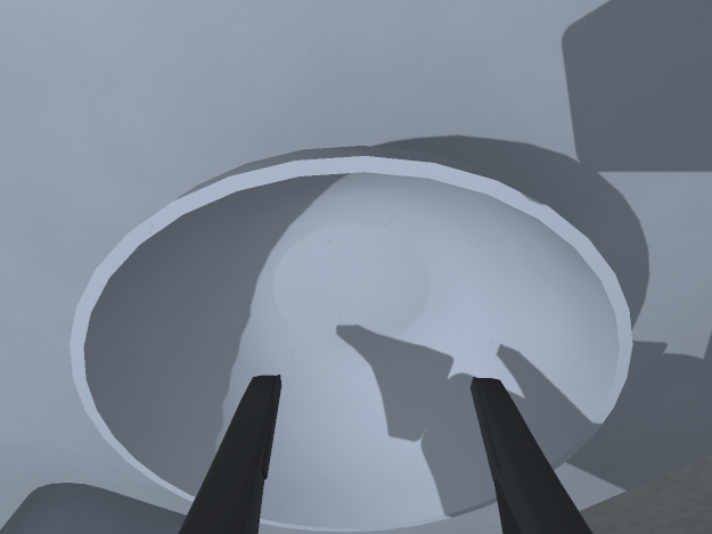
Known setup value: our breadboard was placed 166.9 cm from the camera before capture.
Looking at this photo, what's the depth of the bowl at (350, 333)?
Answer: About 17 cm.
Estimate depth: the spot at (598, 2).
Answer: About 11.1 cm.
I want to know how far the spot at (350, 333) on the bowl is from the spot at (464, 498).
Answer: About 6.9 cm.
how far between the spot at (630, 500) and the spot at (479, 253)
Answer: About 228.5 cm.
